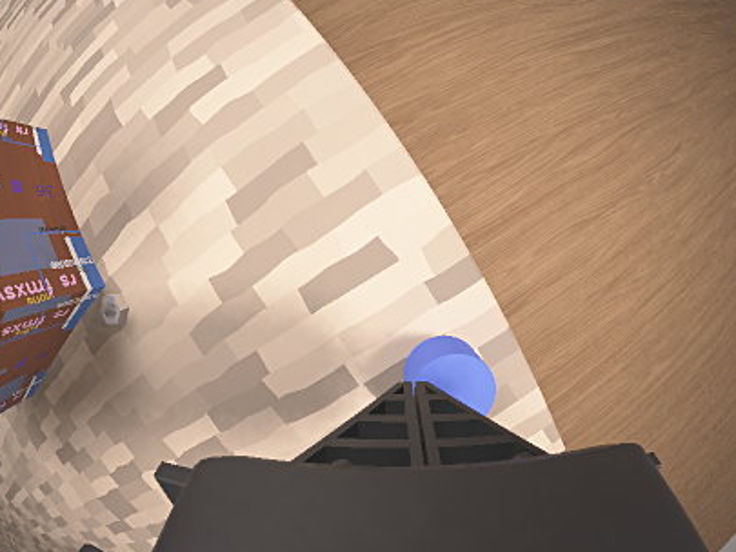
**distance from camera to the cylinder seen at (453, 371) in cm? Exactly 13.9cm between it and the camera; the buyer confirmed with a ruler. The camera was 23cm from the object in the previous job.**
13.9 centimetres.

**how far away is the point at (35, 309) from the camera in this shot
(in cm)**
11.3 centimetres.

